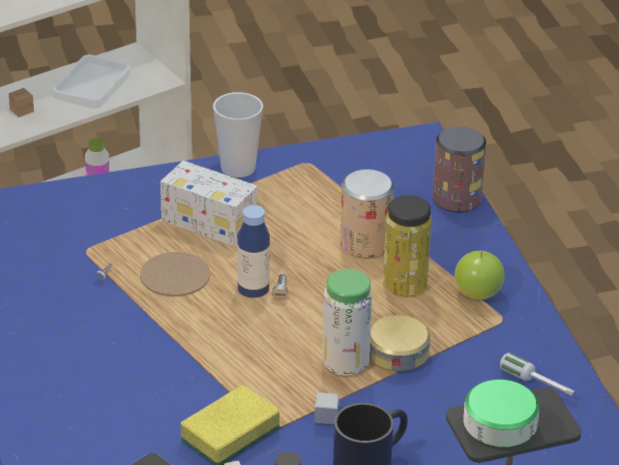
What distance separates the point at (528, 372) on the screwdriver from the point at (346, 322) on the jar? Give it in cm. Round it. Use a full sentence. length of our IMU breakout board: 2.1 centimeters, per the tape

The point at (528, 372) on the screwdriver and the point at (346, 322) on the jar are 26 centimeters apart.

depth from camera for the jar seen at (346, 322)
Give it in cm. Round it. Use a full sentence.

Along the camera's viewing axis, the jar seen at (346, 322) is 272 centimeters out.

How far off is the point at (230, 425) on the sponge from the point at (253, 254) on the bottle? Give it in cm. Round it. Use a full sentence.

A straight line from the point at (253, 254) on the bottle to the point at (230, 425) on the sponge would be 31 centimeters long.

